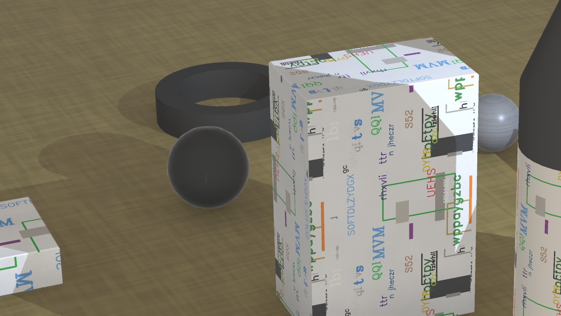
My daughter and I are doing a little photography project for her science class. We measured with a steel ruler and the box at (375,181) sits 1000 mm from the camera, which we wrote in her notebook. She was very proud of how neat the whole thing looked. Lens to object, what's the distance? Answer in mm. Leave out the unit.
1000
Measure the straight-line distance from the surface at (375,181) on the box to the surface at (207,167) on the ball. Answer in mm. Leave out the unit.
193
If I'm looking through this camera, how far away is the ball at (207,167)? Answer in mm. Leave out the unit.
1165
